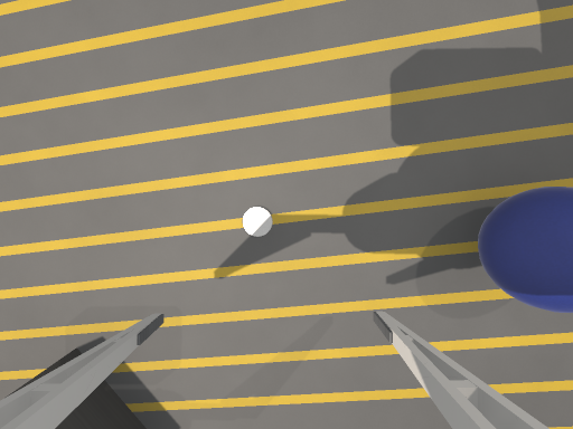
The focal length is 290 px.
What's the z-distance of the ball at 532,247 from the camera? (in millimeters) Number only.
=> 116
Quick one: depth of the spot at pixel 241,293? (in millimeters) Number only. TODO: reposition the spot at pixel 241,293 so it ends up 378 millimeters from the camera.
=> 179
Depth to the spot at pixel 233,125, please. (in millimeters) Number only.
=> 168
